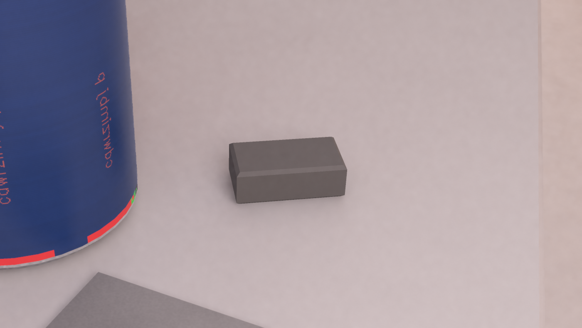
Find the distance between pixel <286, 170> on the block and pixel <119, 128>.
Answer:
0.056 m
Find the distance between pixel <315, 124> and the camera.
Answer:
Depth: 0.322 m.
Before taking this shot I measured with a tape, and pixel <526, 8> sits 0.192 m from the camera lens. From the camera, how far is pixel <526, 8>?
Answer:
I'll go with the given 0.192 m.
